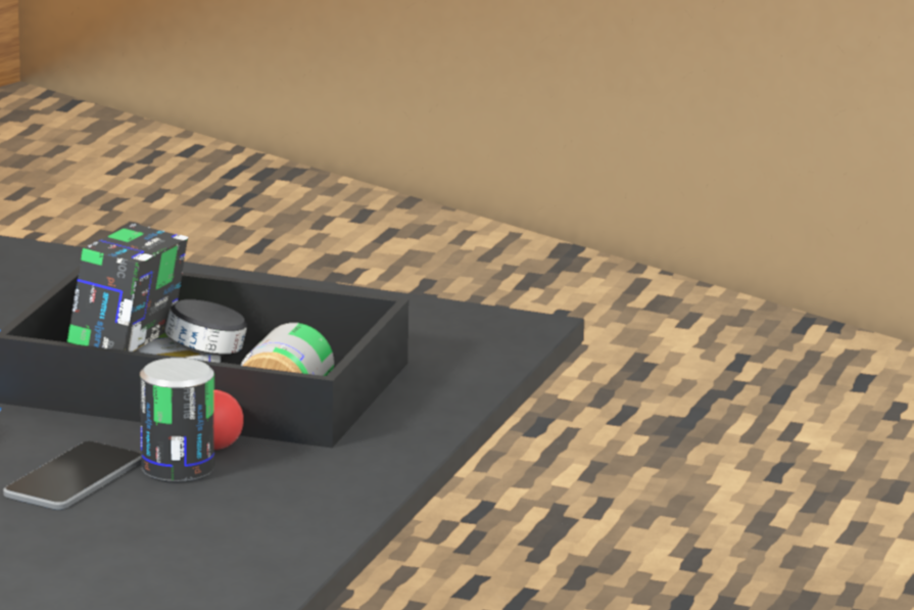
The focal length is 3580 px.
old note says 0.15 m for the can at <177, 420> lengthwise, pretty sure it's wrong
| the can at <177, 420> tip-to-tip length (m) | 0.13 |
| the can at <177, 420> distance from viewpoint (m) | 3.59 |
